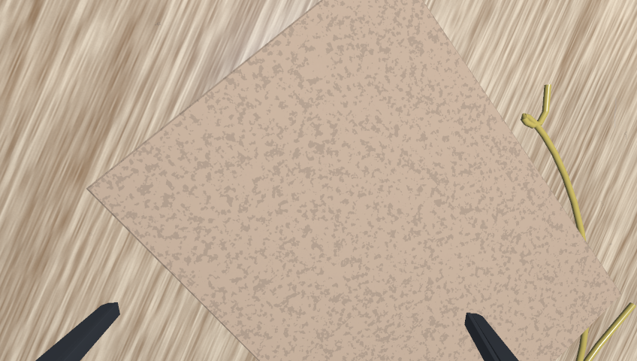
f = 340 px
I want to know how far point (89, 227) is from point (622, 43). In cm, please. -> about 34.4 centimeters
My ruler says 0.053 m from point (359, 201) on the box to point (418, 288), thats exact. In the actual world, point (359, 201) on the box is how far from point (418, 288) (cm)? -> 5.3 centimeters
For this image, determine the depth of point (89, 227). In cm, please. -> about 19.1 centimeters
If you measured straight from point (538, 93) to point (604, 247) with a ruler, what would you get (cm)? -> about 13 centimeters
